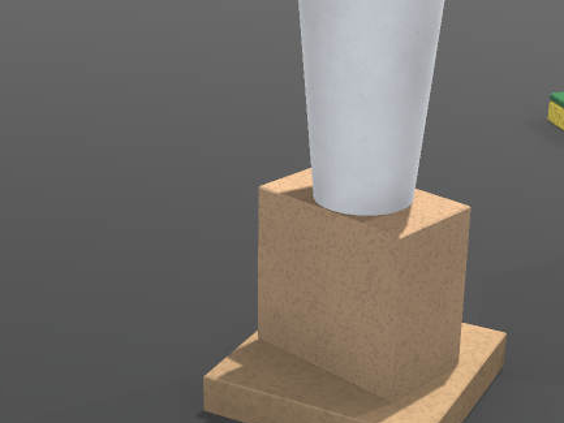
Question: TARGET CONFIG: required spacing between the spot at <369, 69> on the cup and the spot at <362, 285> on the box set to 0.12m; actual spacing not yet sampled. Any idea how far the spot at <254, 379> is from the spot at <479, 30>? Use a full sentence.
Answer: A string stretched from the spot at <254, 379> to the spot at <479, 30> would measure 0.808m.

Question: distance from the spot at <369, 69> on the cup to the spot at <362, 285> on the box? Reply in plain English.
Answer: Straight-line distance, the spot at <369, 69> on the cup to the spot at <362, 285> on the box: 0.099m.

